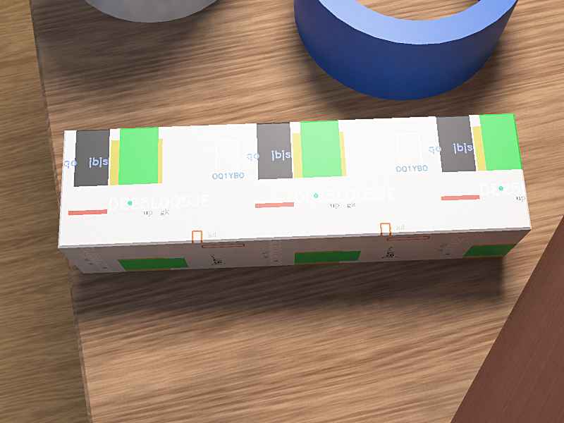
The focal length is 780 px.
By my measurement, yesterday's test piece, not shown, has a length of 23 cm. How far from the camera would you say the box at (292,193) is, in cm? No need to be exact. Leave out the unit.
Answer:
29
